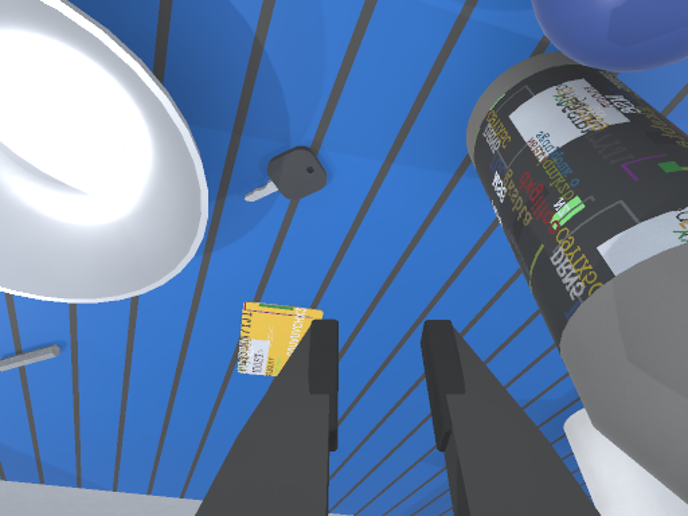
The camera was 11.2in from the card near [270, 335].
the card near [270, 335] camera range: 11.2in
